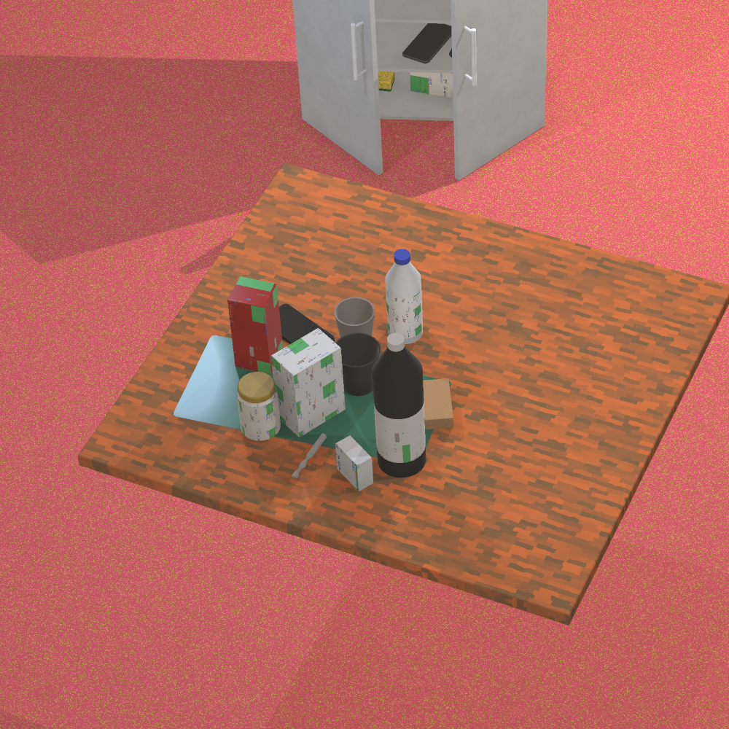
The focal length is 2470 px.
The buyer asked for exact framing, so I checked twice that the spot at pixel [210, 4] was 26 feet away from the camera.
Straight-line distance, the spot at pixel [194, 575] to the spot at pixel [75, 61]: 7 feet.
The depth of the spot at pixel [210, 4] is 26 feet.
